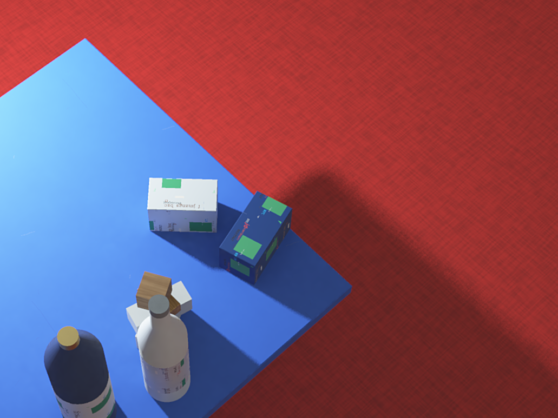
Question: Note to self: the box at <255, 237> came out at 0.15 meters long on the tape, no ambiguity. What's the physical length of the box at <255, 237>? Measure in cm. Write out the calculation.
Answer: True size ≈ 15.0 cm (your figure)
Answer: 15.0 cm
